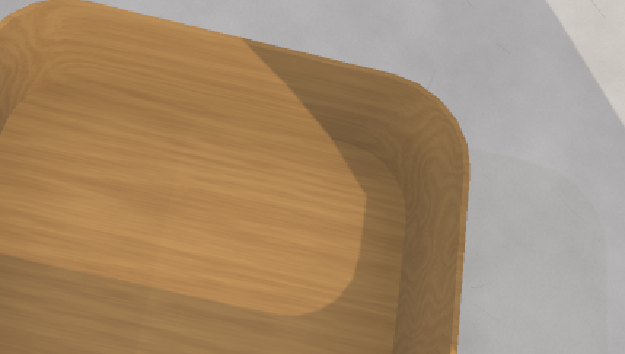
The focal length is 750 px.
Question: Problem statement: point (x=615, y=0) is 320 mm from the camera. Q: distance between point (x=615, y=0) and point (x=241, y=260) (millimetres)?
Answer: Measured point to point, point (x=615, y=0) and point (x=241, y=260) are 189 mm apart.

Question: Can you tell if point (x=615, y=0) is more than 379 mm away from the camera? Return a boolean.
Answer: False

